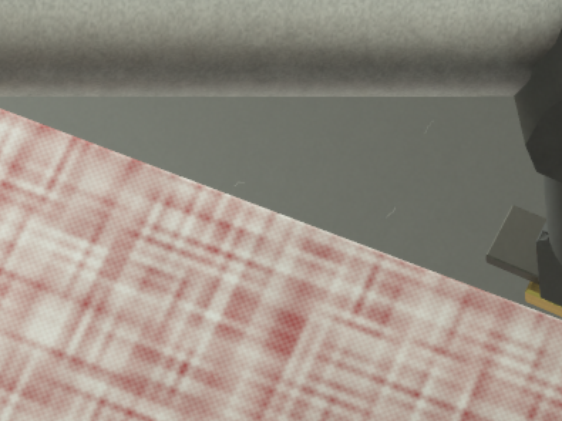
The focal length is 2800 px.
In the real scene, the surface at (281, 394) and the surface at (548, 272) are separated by 182 mm, point to point.
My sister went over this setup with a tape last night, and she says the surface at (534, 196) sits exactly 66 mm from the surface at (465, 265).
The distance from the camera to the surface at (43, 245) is 1005 mm.
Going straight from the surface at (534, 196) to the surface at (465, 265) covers 66 mm.
